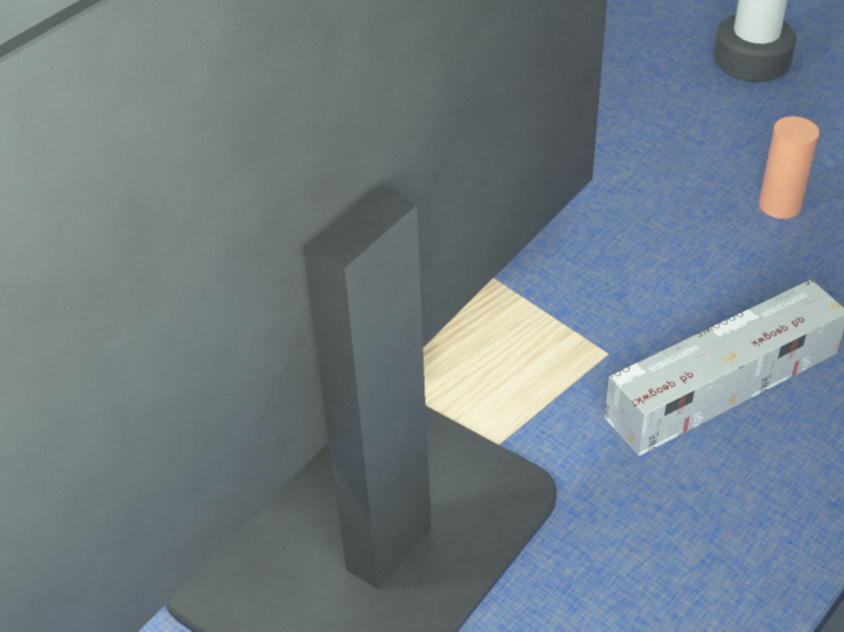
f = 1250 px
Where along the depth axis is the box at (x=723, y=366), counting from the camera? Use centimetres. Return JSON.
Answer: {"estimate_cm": 85.7}
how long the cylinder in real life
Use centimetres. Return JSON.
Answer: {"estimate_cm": 8.6}
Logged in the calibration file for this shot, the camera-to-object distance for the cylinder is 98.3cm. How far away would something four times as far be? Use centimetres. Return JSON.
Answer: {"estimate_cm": 393.2}
